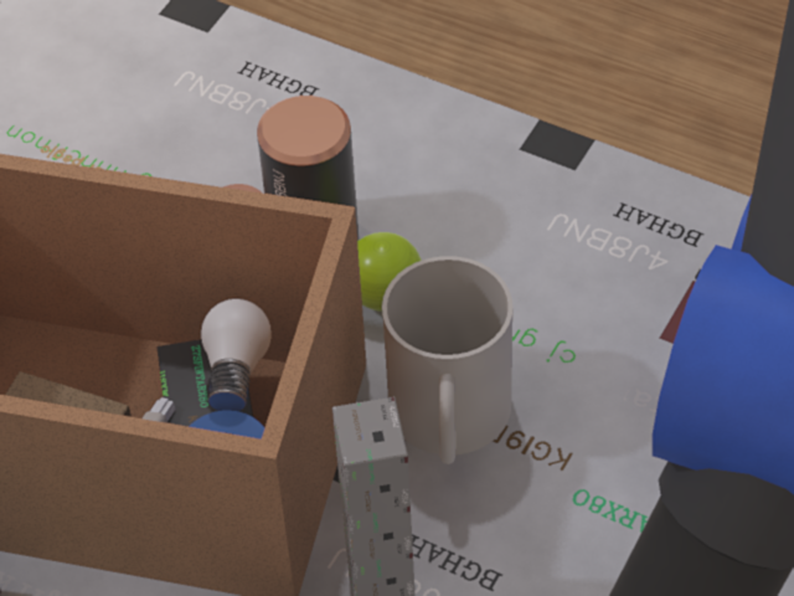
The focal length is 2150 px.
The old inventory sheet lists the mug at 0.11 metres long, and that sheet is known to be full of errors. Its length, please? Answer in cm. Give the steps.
Depth ~ 142.6 cm
Edges: (447, 256), (447, 463)
Span in the image = 463 - 256 = 207 px
Physical span = depth * span in the image / focal length = 142.6 * 207 / 2150 = 13.7 cm
